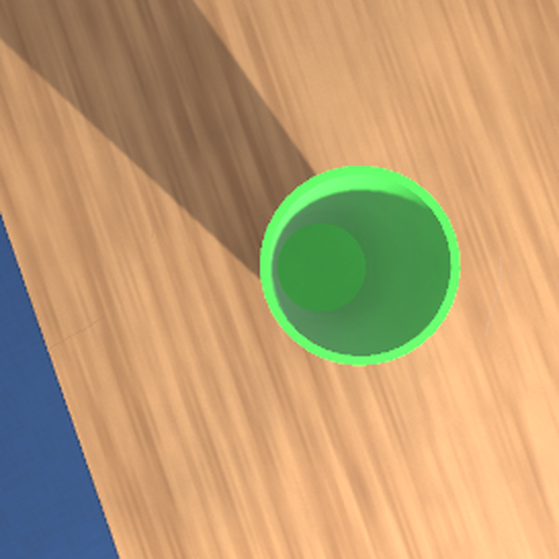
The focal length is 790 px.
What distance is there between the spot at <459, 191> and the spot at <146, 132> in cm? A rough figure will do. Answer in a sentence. That's roughly 15 centimeters.
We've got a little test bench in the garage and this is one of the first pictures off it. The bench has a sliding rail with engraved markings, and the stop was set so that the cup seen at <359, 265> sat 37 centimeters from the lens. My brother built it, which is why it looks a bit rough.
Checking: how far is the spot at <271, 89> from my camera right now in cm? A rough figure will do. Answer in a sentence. It's 37 centimeters away.
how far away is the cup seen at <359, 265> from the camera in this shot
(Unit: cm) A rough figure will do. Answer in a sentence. The stated value is 37 centimeters.
